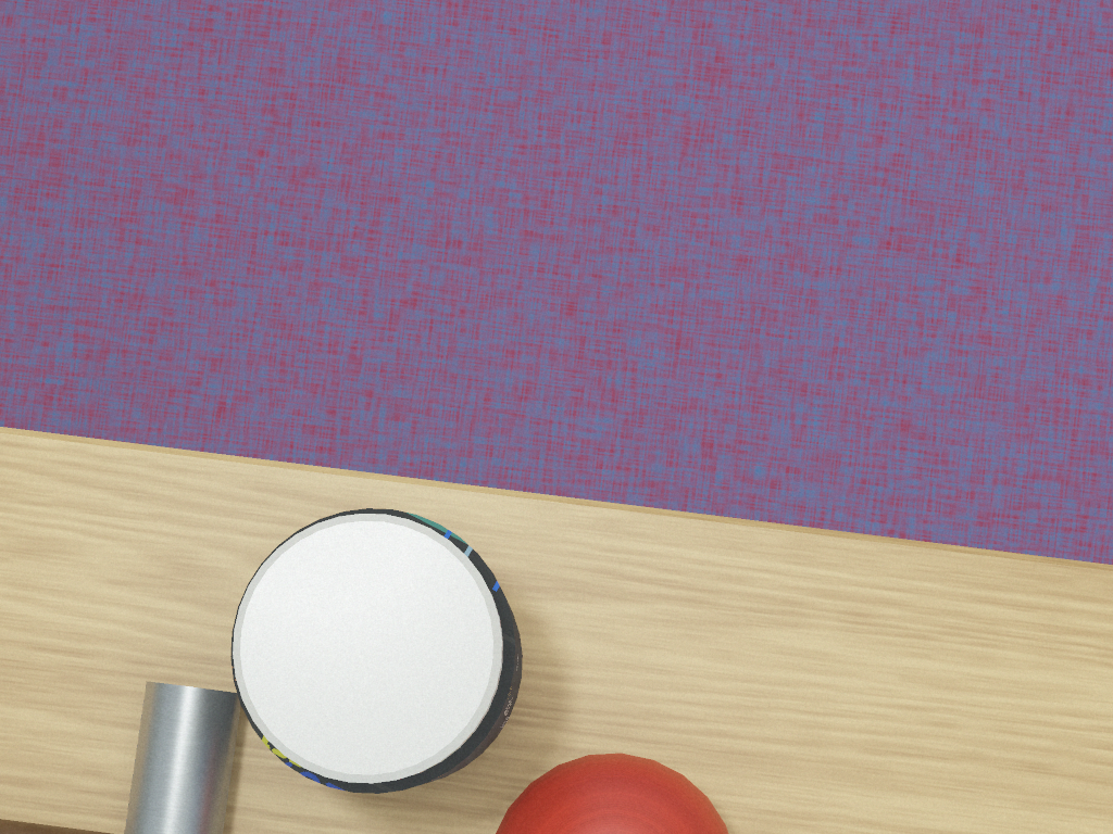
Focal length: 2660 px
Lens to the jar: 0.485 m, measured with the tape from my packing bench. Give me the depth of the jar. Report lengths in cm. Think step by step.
Depth = 48.5 cm, as given
There's nothing to calculate: the depth is 48.5 cm.
